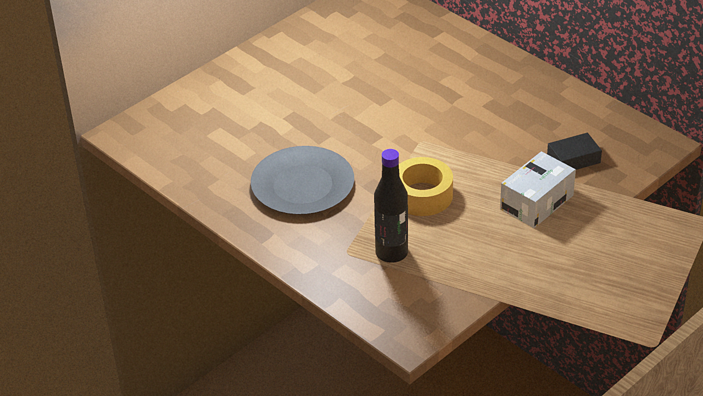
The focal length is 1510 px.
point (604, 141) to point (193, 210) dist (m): 0.82
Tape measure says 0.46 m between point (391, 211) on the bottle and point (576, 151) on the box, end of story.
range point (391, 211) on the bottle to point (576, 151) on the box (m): 0.46
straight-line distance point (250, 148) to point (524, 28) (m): 0.65
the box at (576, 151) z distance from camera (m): 2.93
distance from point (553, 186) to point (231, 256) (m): 1.07
